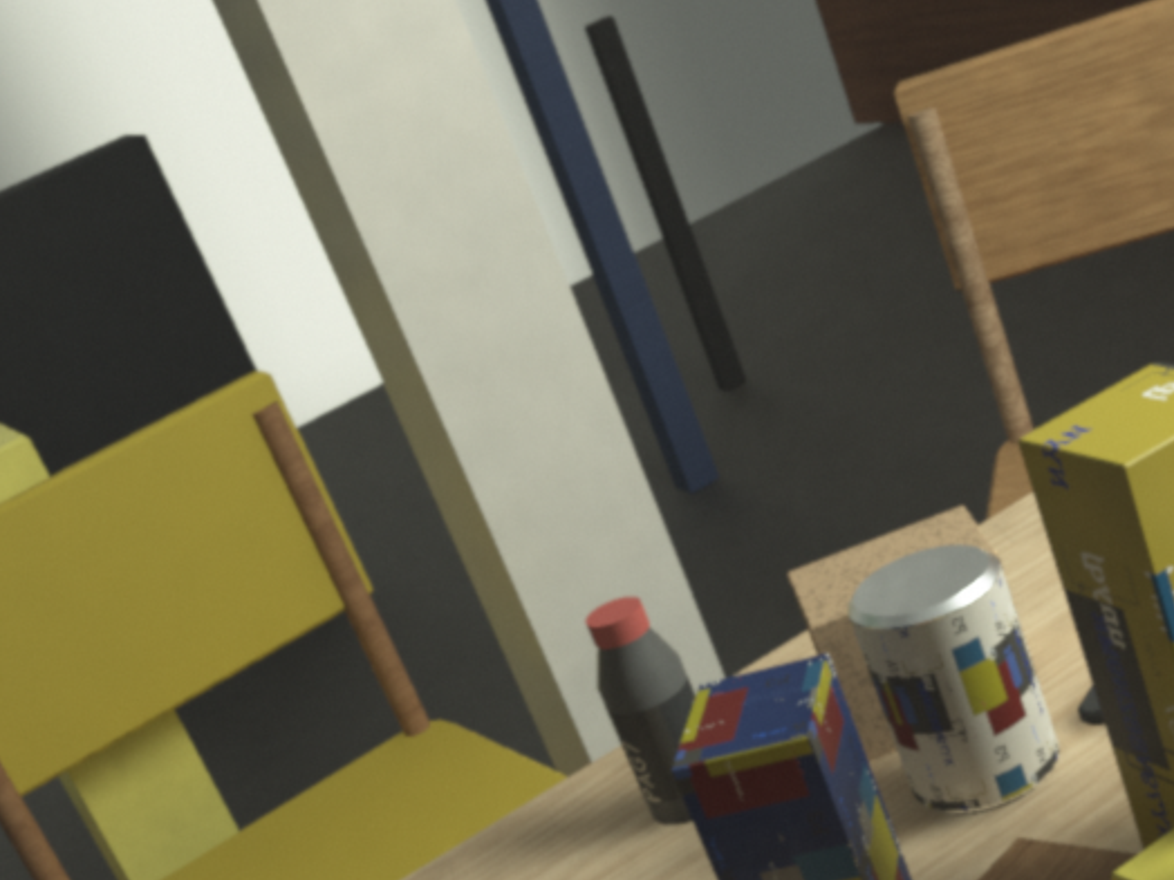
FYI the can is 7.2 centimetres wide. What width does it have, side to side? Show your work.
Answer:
Actual size = 7.2 cm (from the question)
No estimate is needed, so the answer is 7.2 cm.
